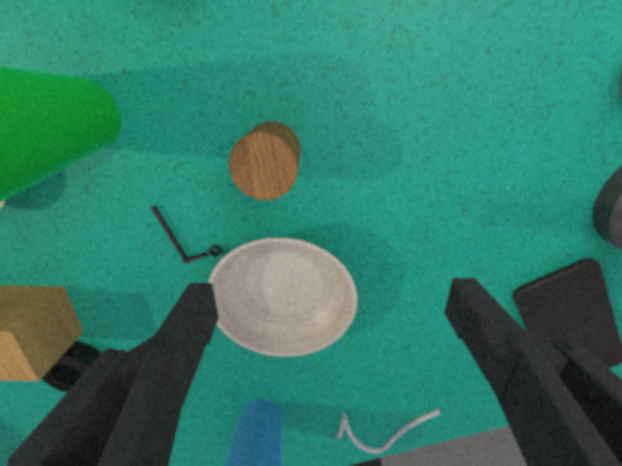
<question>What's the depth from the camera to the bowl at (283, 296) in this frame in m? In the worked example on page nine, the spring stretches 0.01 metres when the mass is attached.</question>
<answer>Approximately 0.285 metres</answer>
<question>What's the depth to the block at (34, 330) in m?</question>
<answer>Approximately 0.257 metres</answer>
